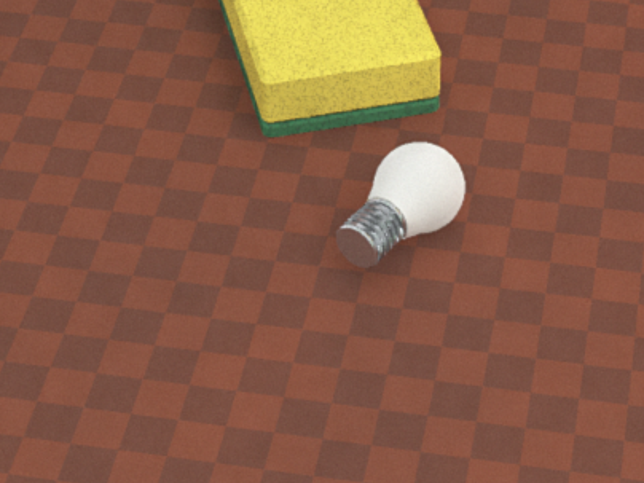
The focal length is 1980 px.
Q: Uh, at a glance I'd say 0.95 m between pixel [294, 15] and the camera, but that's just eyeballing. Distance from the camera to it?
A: 0.707 m
